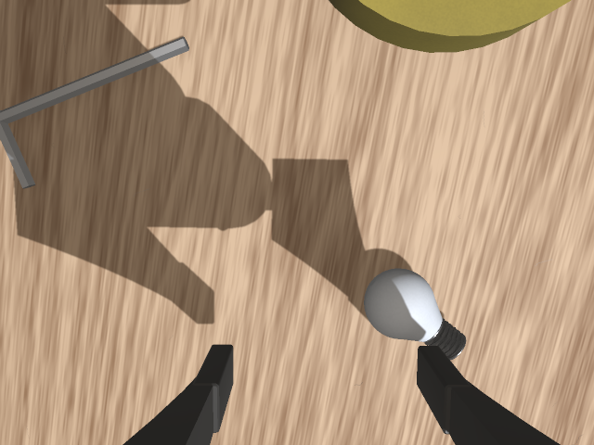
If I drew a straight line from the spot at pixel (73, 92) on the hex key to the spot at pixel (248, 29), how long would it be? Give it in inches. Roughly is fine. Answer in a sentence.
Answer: Going straight from the spot at pixel (73, 92) on the hex key to the spot at pixel (248, 29) covers 3 inches.
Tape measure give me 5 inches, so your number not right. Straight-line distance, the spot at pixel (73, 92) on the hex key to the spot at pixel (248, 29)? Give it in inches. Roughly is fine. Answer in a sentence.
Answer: As the crow flies, the spot at pixel (73, 92) on the hex key to the spot at pixel (248, 29) is 5 inches.
